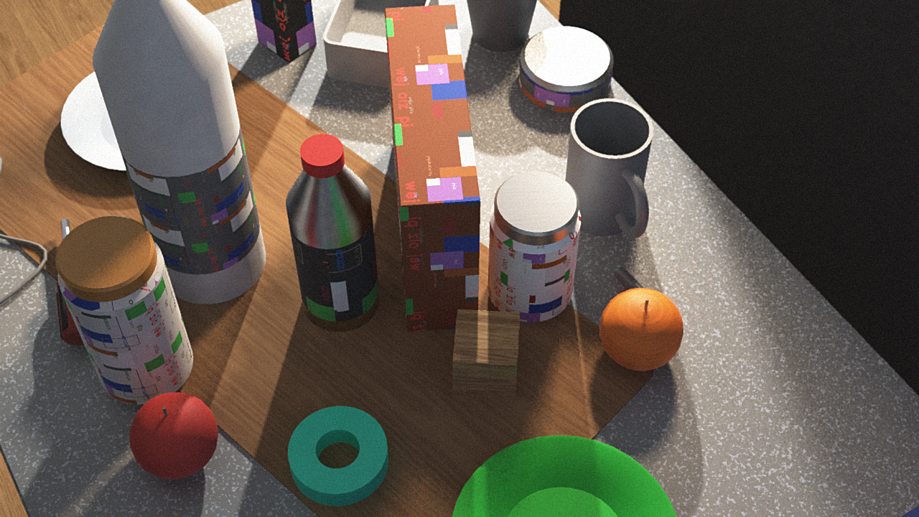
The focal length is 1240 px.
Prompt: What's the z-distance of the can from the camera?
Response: 111.4 cm.

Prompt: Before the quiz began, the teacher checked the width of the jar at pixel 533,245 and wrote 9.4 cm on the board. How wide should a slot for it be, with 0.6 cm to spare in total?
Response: 10 cm.

